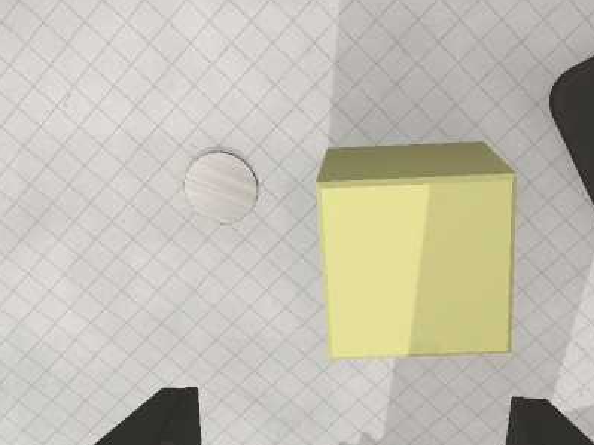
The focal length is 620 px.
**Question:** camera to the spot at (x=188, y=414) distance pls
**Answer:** 110 mm

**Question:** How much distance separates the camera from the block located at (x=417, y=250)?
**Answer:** 158 mm

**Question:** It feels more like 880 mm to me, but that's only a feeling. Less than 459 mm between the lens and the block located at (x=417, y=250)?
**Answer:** yes

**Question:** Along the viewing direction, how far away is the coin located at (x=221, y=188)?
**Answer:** 210 mm

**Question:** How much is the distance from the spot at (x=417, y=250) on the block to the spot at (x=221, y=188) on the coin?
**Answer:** 79 mm

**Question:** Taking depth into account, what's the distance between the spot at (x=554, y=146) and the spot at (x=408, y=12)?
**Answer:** 64 mm

